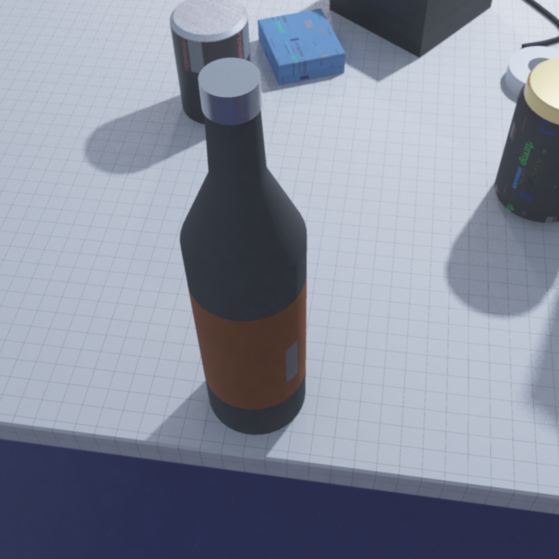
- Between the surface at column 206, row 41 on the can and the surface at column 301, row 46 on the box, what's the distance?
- 15.5 cm
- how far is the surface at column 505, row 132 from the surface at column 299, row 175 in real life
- 21.6 cm
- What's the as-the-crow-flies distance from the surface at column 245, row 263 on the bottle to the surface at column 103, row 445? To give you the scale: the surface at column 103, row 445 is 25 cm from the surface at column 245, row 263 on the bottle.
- 25 cm
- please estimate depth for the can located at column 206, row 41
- 72.9 cm
